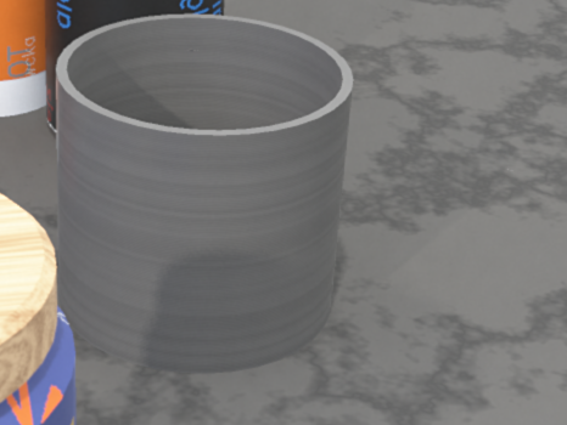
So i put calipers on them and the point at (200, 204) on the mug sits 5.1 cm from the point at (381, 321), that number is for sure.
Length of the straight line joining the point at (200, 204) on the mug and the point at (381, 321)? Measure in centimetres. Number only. 5.1
